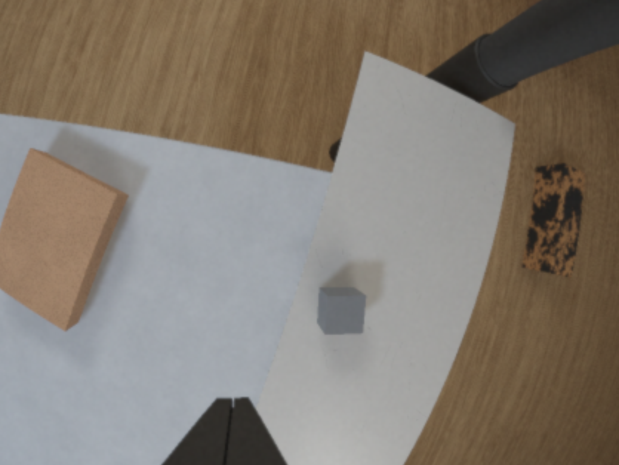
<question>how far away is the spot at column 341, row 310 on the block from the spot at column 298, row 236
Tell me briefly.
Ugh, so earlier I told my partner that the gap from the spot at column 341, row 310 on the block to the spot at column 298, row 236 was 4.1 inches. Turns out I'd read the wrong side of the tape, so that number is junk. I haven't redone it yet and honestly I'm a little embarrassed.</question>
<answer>3.9 inches</answer>
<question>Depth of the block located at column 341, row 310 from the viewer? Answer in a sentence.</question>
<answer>It's 15 inches away.</answer>
